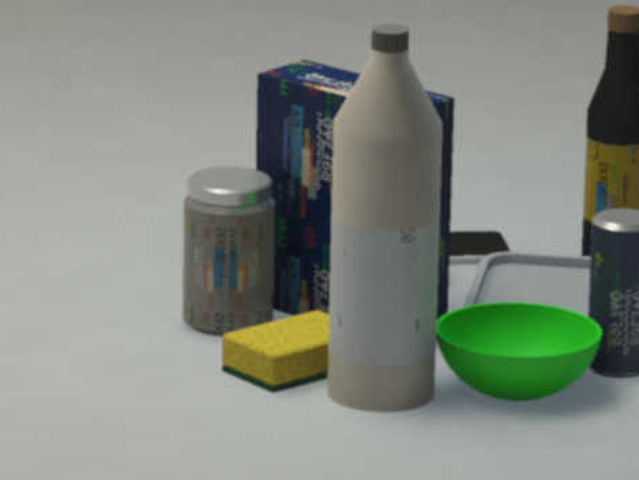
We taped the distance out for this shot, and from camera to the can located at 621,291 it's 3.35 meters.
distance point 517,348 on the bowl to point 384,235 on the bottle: 0.18 meters
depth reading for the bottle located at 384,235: 3.26 meters
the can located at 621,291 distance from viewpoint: 3.35 meters
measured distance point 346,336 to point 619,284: 0.21 meters
